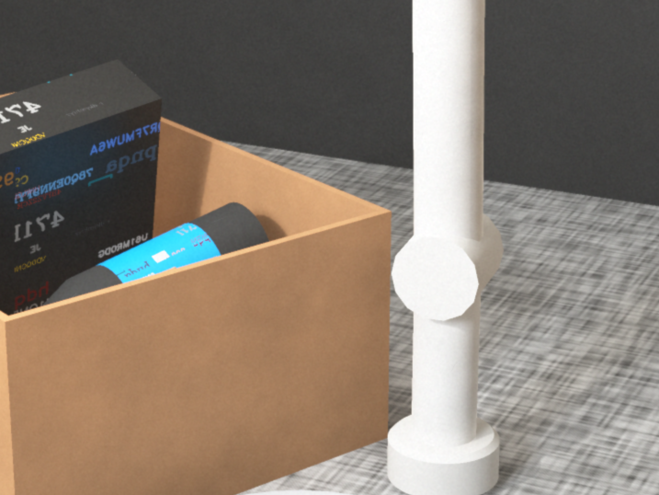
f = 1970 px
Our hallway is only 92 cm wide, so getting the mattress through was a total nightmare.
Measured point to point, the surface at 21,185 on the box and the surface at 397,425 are 30 cm apart.
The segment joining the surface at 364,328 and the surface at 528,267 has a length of 38 cm.
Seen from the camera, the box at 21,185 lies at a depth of 134 cm.
